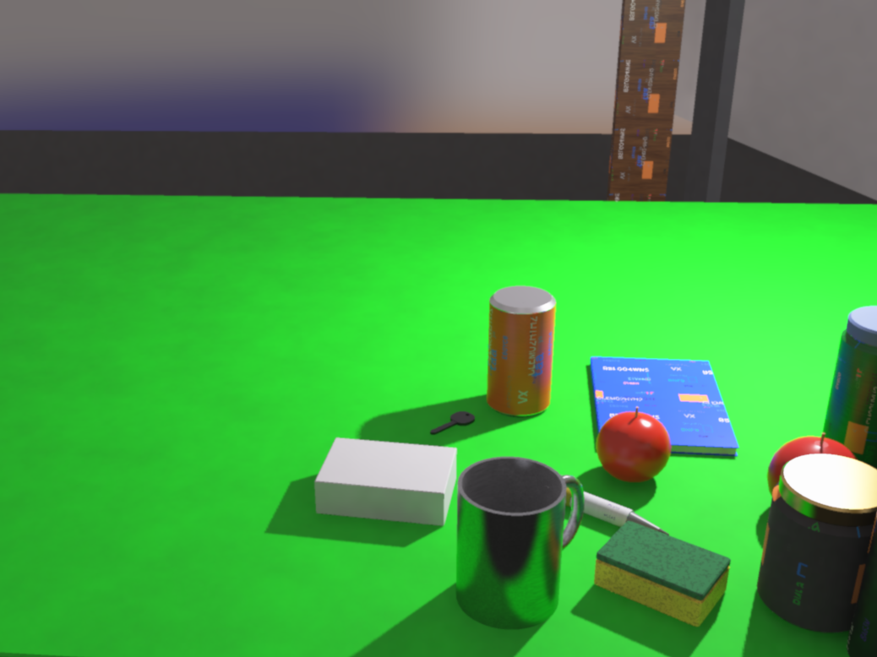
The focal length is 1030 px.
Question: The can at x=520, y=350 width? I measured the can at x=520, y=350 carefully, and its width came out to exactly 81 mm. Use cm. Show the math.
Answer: Actual size = 8.1 cm (your figure)
So the width is 8.1 cm.
